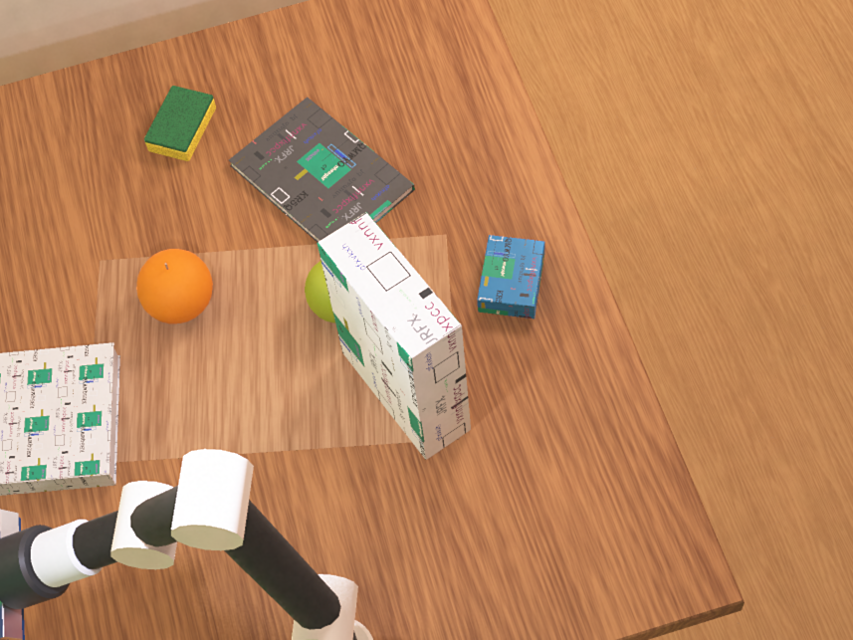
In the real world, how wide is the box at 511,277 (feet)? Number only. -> 0.2
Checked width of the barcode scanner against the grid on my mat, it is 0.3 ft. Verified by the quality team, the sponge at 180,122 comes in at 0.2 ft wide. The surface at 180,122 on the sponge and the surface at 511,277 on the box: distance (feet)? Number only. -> 1.5
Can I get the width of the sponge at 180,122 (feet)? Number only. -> 0.2
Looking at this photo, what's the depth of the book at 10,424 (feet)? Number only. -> 5.4
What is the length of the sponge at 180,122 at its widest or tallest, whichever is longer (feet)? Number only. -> 0.3
